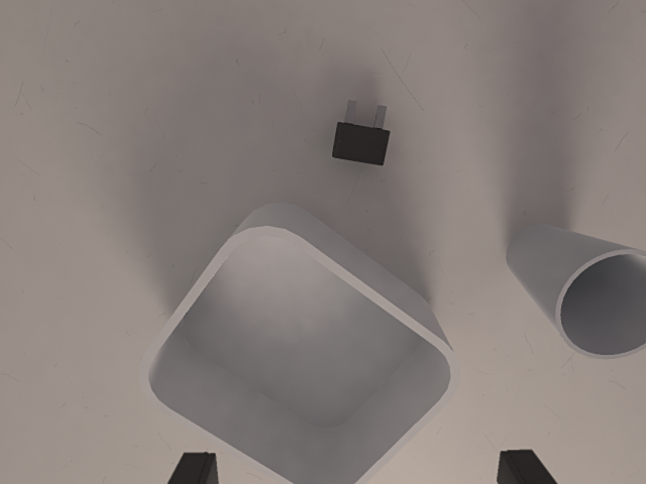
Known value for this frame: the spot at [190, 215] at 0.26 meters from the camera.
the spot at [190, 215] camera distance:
0.26 meters
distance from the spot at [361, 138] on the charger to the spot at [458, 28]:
0.081 meters
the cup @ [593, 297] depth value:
0.231 meters
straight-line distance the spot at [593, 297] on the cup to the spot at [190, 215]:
0.242 meters
